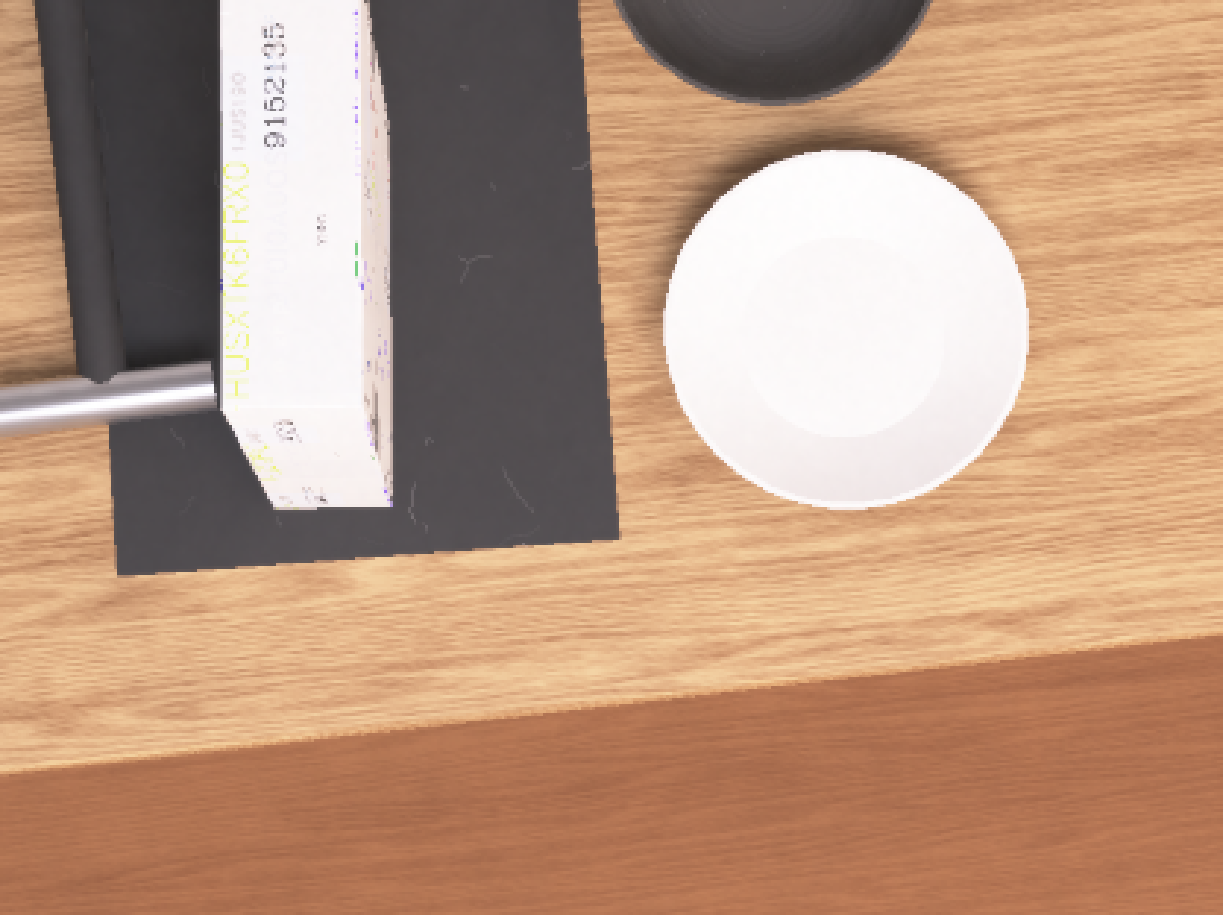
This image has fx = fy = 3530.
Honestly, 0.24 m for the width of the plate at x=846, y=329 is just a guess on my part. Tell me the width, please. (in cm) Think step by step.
Distance ≈ 175.7 cm
Opposite edges: (667, 328), (1027, 328)
Apparent span = 1027 - 667 = 360 px
True span = distance * apparent span / focal length = 175.7 * 360 / 3530 = 17.9 cm
